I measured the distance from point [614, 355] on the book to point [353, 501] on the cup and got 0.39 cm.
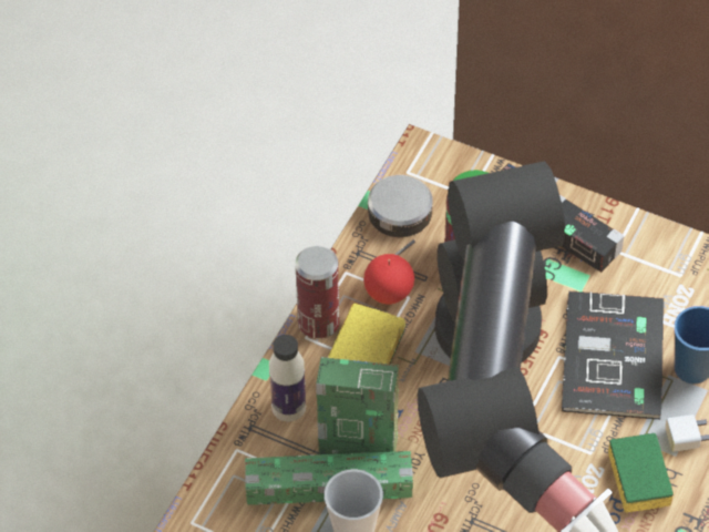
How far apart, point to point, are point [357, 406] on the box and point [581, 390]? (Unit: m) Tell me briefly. I get 0.32 m.
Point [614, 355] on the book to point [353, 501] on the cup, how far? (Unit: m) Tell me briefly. About 0.39 m, going by the photo. Is 0.39 cm a typo?
